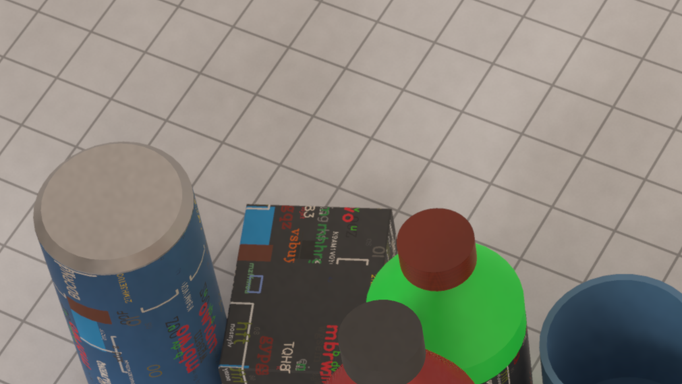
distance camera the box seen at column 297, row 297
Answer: 118.4 cm
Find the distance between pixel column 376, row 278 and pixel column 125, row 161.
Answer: 11.5 cm
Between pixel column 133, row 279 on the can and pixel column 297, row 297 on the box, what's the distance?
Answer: 10.7 cm
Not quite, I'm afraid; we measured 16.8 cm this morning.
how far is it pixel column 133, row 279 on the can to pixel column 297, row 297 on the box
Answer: 16.8 cm
